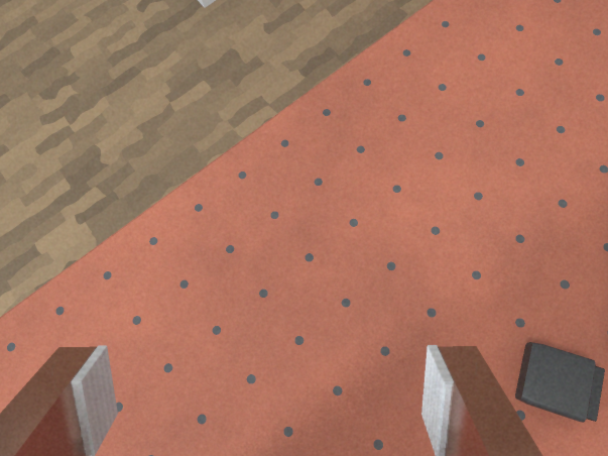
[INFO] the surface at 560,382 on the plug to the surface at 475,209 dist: 4.2 inches
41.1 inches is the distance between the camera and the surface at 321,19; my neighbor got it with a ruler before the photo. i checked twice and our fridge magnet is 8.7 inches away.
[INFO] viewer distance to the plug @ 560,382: 9.3 inches
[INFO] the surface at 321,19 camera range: 41.1 inches
